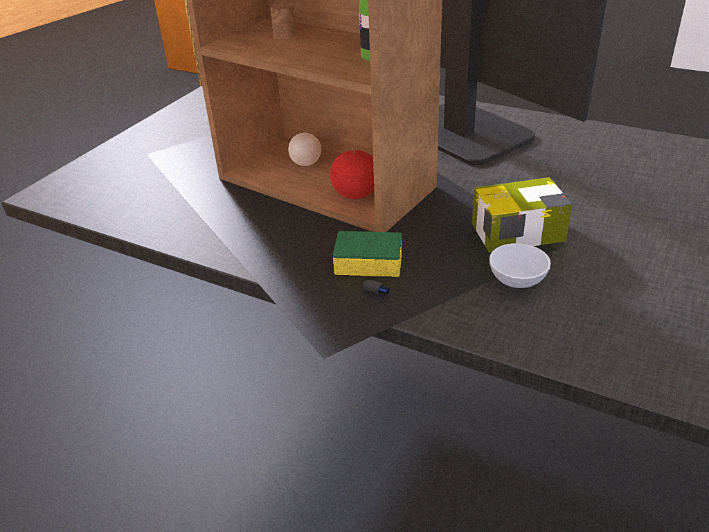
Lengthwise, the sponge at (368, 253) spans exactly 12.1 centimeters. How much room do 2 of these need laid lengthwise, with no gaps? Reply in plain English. That comes to 24.2 centimeters.
